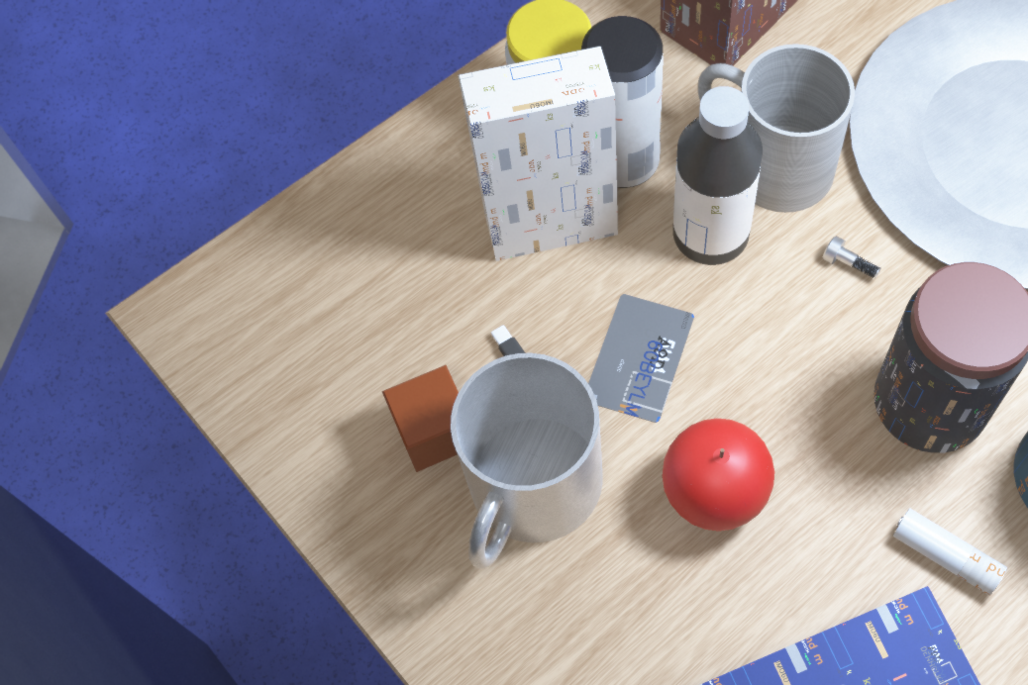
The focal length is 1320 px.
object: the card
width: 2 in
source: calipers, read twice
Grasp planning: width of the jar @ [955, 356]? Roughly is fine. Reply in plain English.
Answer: Width-wise, the jar @ [955, 356] comes in at 3 in.
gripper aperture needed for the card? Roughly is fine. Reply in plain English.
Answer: In reality, the card is 2 in wide.
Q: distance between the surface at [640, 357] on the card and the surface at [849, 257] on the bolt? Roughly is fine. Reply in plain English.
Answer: The direct distance between the surface at [640, 357] on the card and the surface at [849, 257] on the bolt works out to 6 in.
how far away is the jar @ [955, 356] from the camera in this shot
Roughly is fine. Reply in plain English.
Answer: The z-distance from the camera to the jar @ [955, 356] is 29 in.
